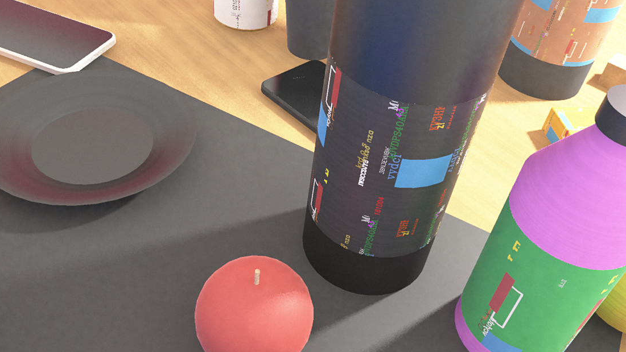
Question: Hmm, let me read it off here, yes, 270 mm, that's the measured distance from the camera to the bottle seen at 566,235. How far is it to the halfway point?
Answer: 135 mm

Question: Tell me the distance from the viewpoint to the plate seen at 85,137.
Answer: 459 mm

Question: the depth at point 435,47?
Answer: 254 mm

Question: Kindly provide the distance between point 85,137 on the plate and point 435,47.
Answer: 309 mm

